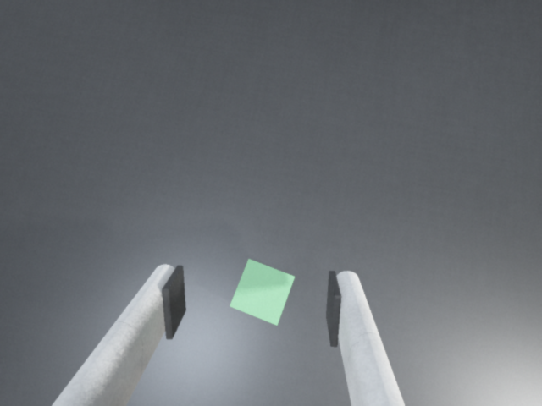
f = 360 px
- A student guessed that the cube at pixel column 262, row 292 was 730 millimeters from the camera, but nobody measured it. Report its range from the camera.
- 145 millimeters
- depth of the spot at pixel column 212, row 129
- 185 millimeters
